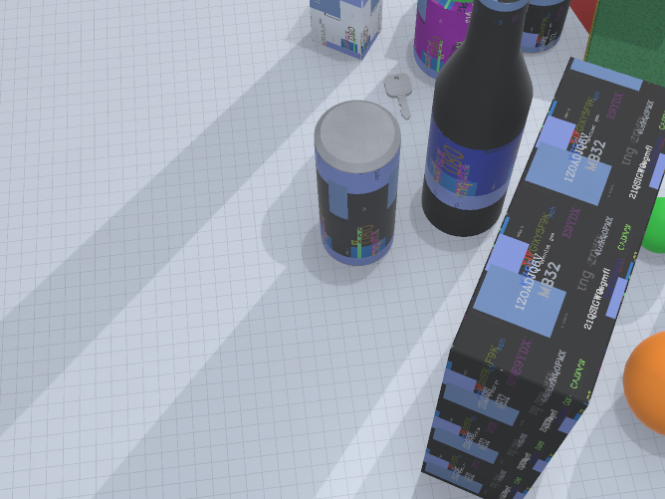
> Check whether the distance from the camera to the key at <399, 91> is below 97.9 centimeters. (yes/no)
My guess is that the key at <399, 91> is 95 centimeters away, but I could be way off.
yes
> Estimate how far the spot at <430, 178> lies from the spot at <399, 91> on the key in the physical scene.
12.3 centimeters
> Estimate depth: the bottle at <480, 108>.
55.2 centimeters
